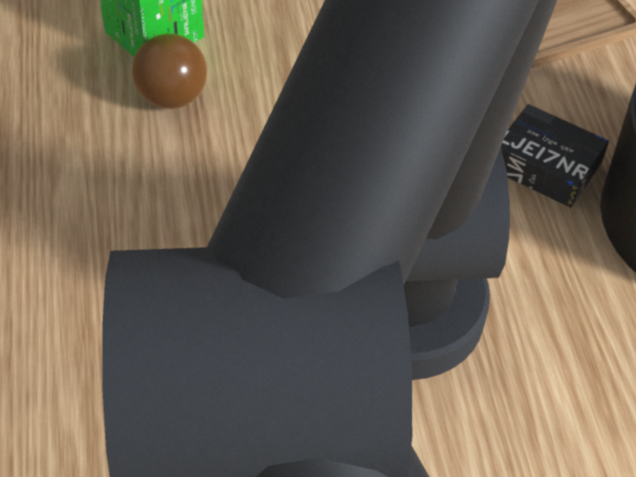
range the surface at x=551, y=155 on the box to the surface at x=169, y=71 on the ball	34 cm.
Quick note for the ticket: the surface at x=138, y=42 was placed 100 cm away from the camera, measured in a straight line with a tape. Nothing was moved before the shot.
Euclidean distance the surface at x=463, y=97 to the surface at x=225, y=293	11 cm.
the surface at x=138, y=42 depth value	100 cm.
